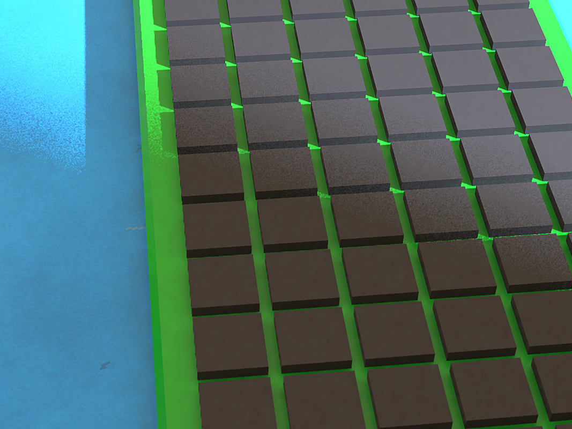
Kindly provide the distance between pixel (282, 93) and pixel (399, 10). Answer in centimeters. 5.5 centimetres
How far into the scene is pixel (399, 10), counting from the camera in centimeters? 38.4 centimetres
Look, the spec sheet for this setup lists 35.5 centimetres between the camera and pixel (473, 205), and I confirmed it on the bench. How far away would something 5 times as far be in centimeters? 177.5 centimetres
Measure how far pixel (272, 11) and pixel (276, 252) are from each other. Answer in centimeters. 10.6 centimetres
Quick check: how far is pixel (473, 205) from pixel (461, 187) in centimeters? 0.6 centimetres
